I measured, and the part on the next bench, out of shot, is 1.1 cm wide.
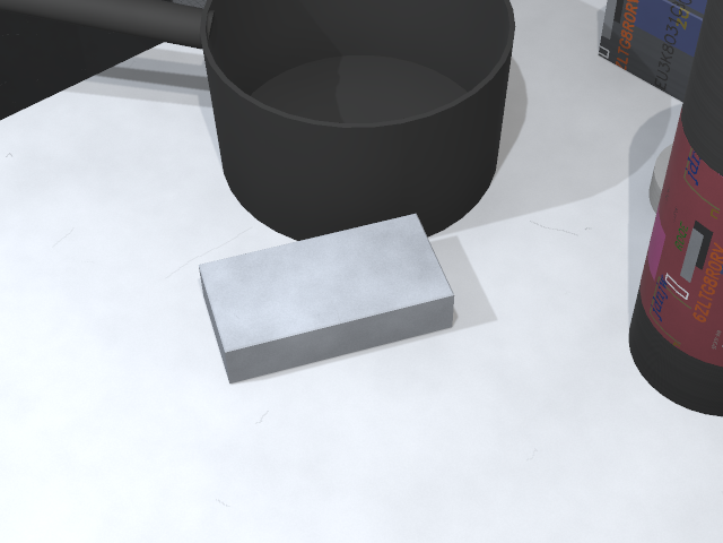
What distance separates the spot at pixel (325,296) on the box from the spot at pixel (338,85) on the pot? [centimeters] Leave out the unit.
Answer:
19.1
